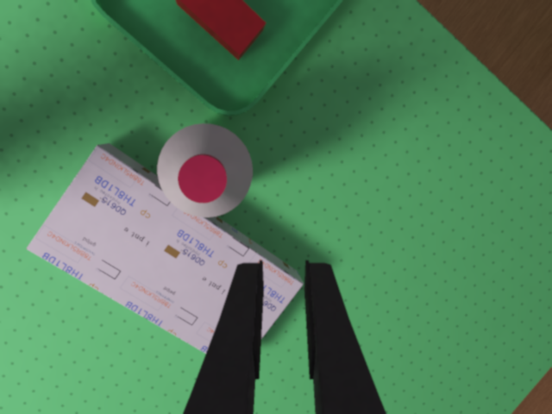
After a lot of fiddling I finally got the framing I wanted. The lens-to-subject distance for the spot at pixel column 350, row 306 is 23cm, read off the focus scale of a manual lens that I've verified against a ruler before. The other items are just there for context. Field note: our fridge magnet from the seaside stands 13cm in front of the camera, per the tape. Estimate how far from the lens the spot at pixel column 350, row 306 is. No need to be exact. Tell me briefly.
23cm from the camera.
